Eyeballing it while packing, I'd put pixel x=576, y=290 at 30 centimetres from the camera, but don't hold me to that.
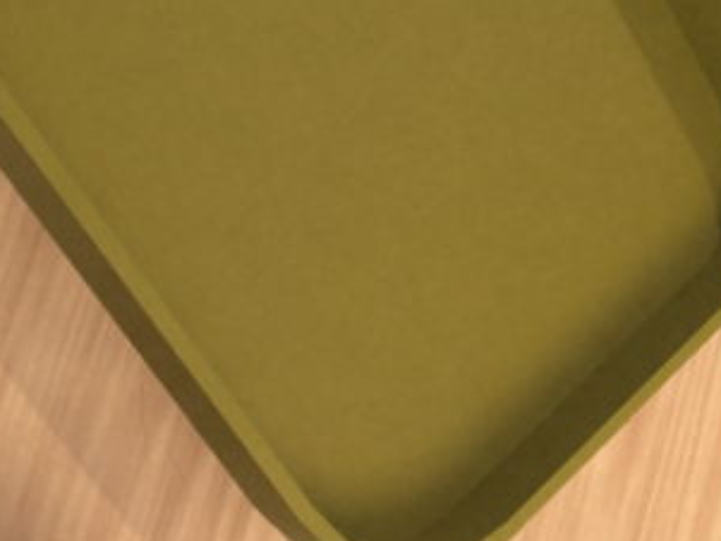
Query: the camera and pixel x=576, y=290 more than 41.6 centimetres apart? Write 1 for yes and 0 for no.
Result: 0
